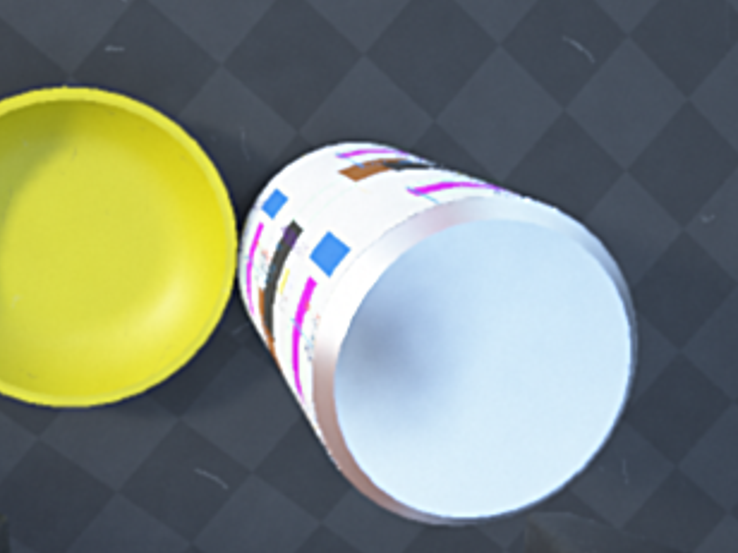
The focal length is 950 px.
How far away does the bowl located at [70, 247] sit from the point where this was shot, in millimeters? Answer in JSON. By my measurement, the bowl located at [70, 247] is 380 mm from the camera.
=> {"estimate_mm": 380}
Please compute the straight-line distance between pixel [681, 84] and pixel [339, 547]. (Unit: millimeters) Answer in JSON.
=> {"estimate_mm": 266}
